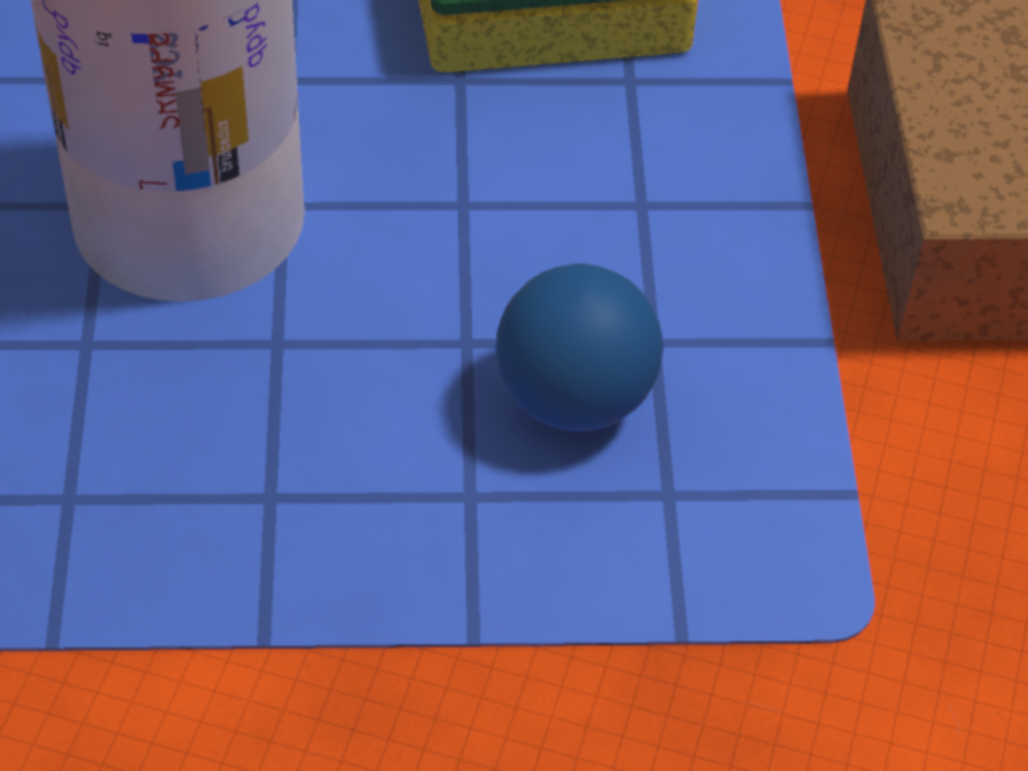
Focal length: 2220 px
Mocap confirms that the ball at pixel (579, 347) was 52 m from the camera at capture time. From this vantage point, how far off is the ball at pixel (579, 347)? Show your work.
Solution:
52 m can't be right, so I'll go by the picture.
True size ≈ 3.9 cm
Endpoints: (497, 346), (662, 346)
Size in the image = 662 - 497 = 165 px
Depth = focal length × true size / size in the image = 2220 × 3.9 / 165 = 52.5 cm
